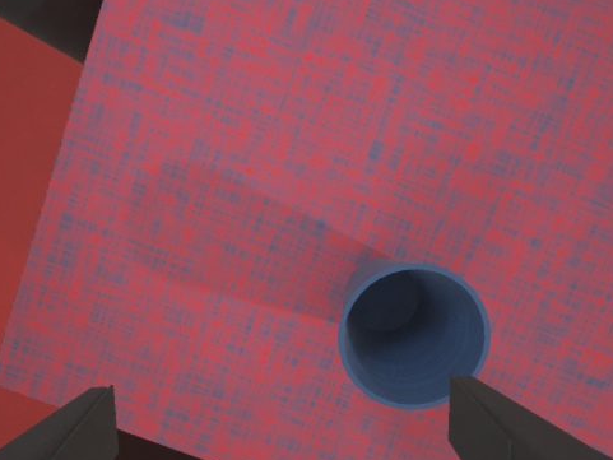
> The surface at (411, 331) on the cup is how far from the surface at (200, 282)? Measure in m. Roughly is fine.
approx. 0.15 meters
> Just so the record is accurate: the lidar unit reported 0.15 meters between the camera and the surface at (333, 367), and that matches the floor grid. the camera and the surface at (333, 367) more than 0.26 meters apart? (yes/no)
no
